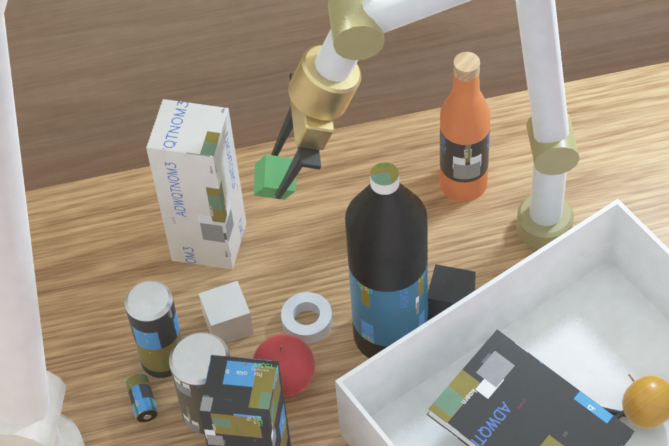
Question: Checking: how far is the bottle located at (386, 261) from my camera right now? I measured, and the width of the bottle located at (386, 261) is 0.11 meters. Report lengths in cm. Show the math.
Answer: Actual size = 11.0 cm, as given
Edge pixels: (348, 262), (427, 256)
Size in pixels = √((427 - 348)² + (262 - 256)²) = 79 px
Focal length ≈ 1680 px
Distance = focal length · actual size / size in pixels = 1680 · 11.0 / 79 = 233.9 cm
